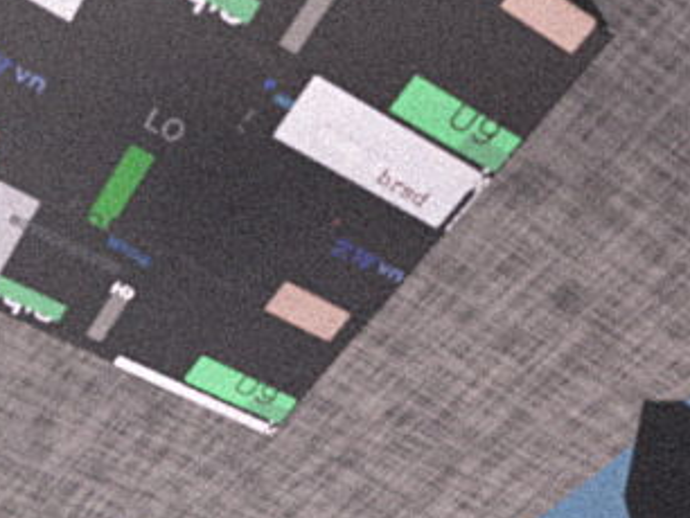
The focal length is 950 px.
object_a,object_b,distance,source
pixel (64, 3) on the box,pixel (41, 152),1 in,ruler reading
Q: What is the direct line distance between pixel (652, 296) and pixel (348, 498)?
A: 3.9 in
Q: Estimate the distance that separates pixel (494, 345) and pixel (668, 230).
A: 1.9 in
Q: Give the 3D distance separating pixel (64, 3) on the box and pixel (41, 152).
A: 1 in
